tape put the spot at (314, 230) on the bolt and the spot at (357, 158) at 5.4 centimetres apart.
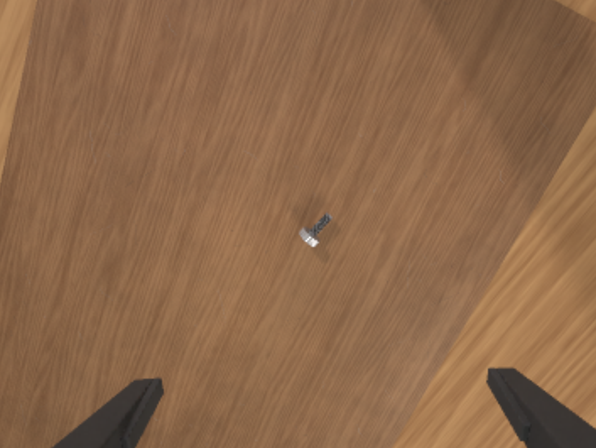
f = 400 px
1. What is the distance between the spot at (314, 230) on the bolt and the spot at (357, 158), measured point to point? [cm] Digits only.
5.4
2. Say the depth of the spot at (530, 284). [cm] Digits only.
26.9
